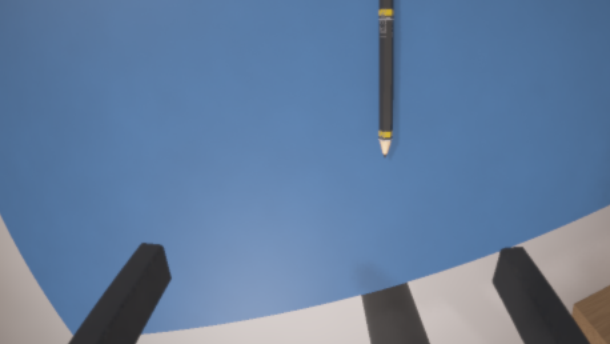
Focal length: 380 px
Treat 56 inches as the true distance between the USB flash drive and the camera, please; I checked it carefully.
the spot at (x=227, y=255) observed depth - 8.3 inches
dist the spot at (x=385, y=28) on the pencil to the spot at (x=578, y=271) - 67.9 inches
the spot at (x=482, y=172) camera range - 7.5 inches
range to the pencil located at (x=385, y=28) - 6.3 inches
